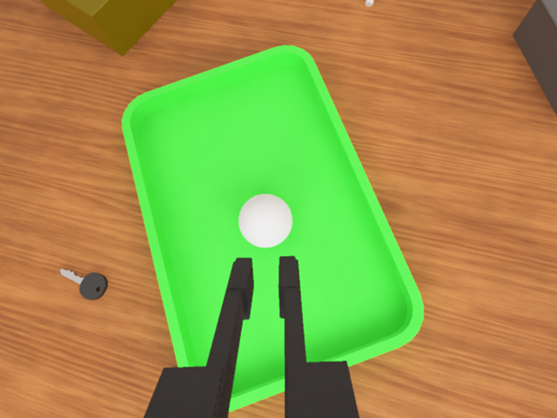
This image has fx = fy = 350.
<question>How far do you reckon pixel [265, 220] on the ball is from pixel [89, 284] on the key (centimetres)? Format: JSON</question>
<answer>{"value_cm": 15.6}</answer>
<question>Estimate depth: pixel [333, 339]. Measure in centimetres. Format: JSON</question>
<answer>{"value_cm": 25.5}</answer>
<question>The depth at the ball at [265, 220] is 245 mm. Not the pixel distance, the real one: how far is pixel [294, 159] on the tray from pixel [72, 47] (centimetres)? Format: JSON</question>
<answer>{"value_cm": 25.9}</answer>
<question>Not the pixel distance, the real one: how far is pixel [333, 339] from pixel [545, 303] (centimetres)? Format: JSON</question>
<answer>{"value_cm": 15.5}</answer>
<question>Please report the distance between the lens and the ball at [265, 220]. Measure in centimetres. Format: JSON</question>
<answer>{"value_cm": 24.5}</answer>
